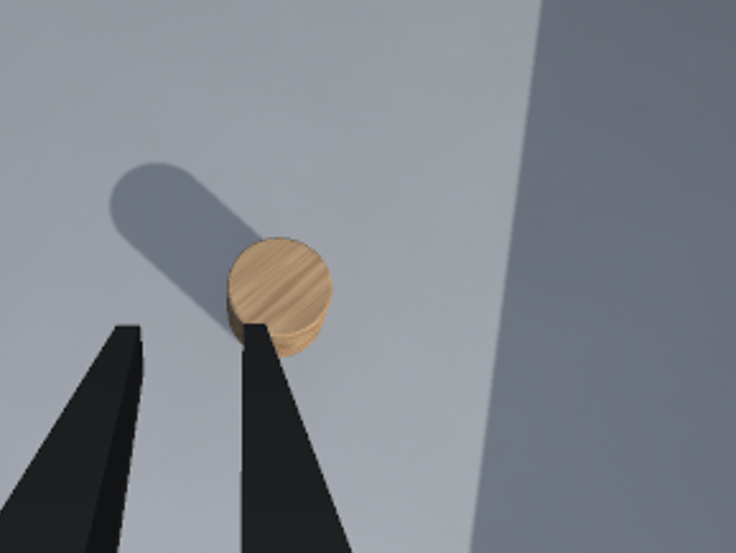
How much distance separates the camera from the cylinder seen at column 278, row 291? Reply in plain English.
Estimated at 22.8 centimetres.
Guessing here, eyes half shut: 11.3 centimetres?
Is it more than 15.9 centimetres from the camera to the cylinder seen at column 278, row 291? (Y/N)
Y
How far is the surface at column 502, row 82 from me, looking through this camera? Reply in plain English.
Somewhere near 28.8 centimetres.
